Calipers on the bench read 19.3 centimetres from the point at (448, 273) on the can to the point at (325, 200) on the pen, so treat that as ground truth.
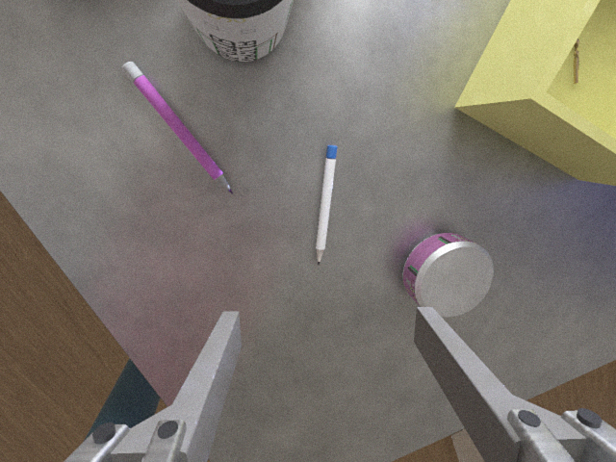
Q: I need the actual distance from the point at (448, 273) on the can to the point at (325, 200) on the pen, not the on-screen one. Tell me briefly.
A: 19.3 centimetres
